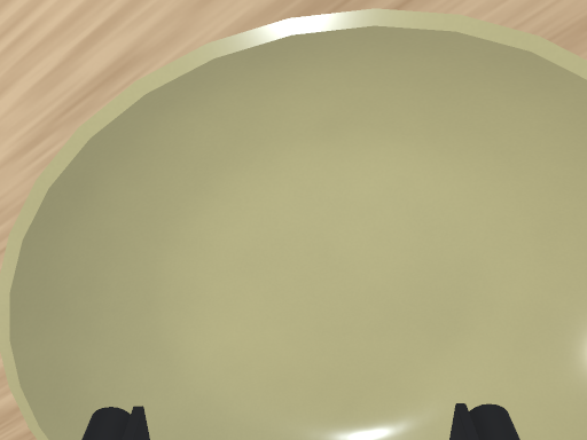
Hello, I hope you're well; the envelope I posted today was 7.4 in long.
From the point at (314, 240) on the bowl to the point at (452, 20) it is 3.1 in.
